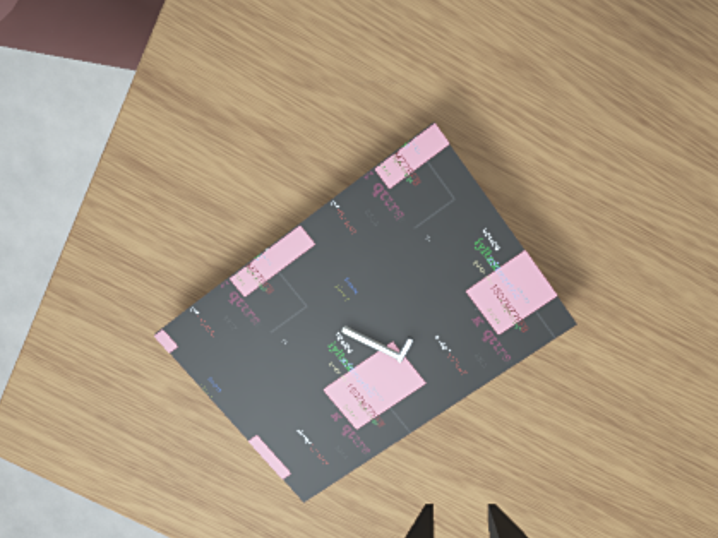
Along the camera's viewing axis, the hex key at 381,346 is 29 centimetres out.
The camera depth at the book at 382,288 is 29 centimetres.
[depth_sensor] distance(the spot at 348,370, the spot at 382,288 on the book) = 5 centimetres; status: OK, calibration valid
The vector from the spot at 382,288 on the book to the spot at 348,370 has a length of 5 centimetres.
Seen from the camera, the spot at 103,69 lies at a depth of 108 centimetres.
